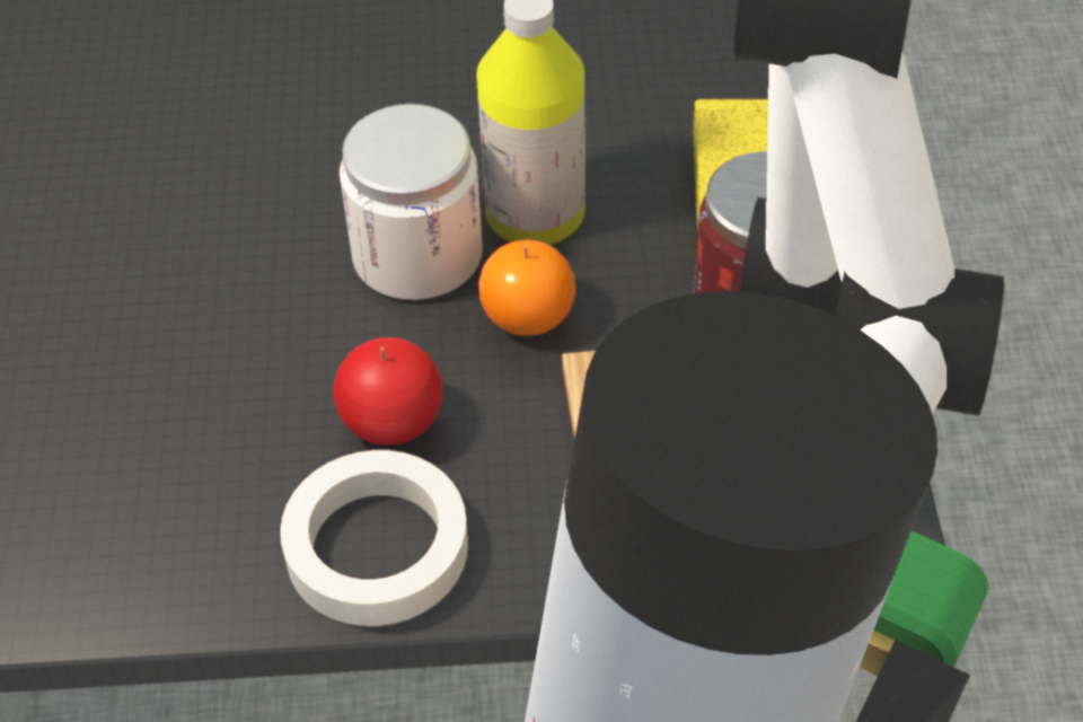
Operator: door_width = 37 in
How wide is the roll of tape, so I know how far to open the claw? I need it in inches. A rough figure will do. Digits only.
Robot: 4
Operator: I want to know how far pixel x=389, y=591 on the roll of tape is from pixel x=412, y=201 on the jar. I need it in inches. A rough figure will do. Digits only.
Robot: 10
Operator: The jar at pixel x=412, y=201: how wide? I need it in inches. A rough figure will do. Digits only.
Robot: 3
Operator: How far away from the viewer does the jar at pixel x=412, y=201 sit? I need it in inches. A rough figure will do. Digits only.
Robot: 43
